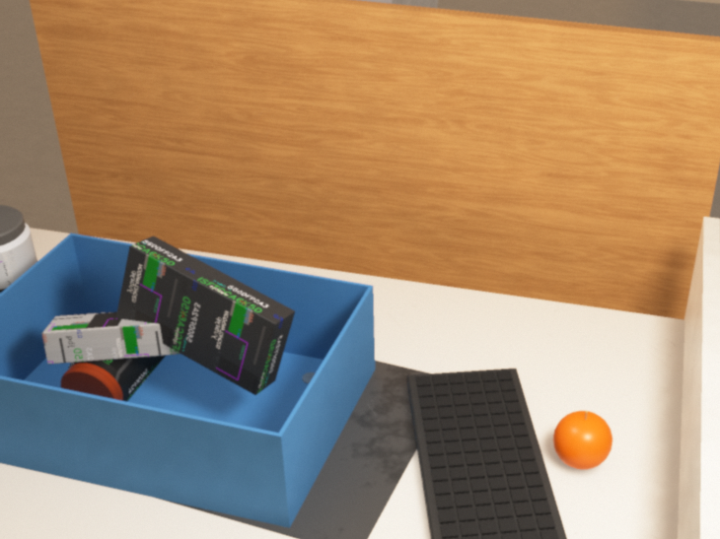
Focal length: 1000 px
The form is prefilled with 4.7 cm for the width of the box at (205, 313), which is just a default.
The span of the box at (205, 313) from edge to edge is 9.9 cm.
